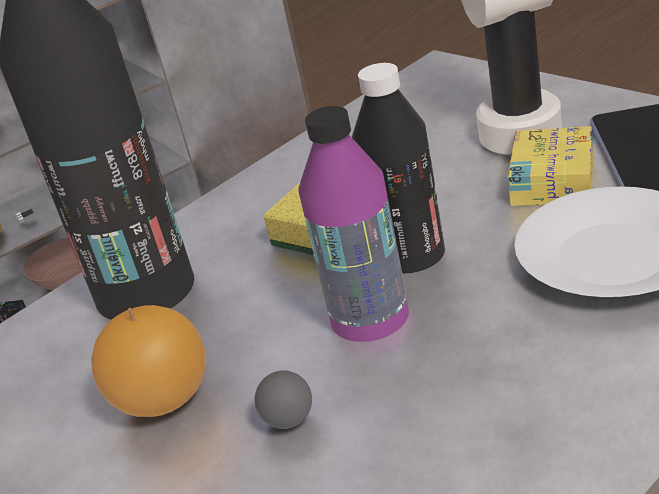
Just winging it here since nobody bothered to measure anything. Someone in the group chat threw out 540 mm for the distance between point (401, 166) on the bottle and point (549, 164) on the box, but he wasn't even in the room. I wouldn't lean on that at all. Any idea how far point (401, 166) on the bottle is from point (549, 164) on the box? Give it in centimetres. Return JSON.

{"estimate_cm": 16.2}

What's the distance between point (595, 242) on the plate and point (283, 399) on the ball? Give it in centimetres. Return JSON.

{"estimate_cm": 29.3}

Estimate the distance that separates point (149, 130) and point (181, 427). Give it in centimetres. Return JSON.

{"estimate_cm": 168.8}

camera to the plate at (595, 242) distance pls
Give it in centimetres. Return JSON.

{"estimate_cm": 82}

